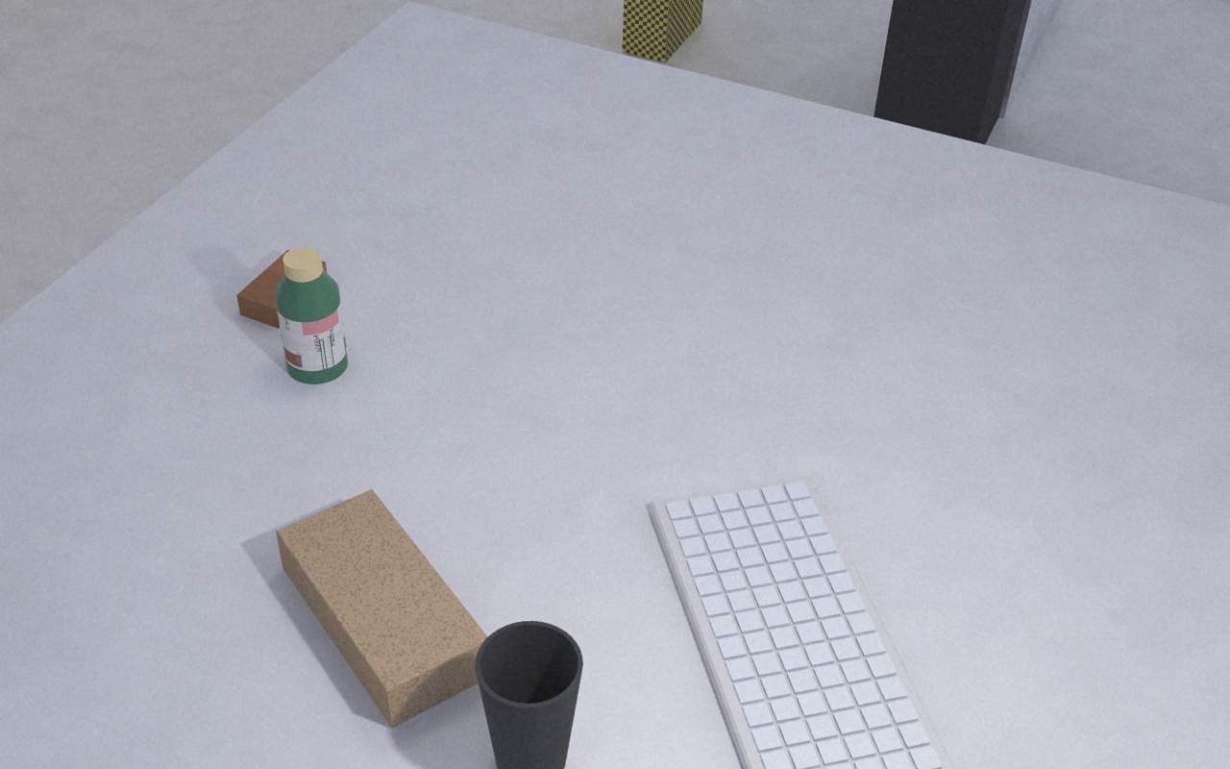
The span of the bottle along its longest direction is 11.9 cm.
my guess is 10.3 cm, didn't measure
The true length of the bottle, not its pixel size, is 11.9 cm.
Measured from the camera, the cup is 92 cm away.
